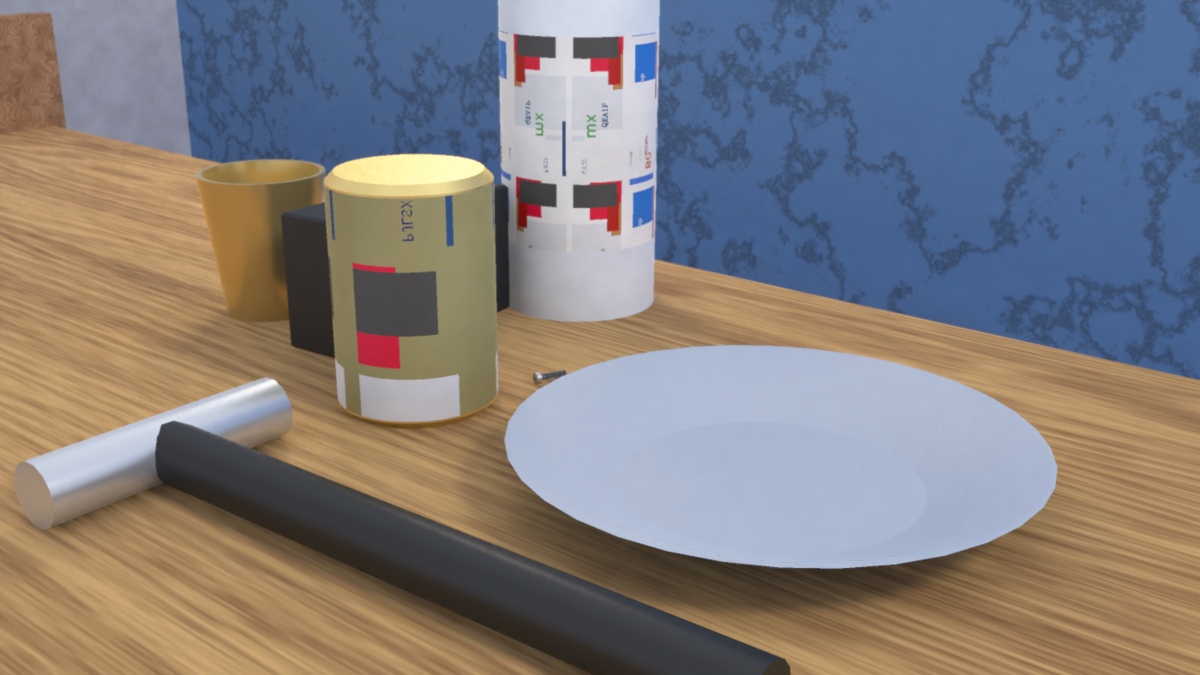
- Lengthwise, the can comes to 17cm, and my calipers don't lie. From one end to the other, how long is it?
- 17cm.
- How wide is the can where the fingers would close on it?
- 10cm.
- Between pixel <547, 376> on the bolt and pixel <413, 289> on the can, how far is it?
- 14.2cm.
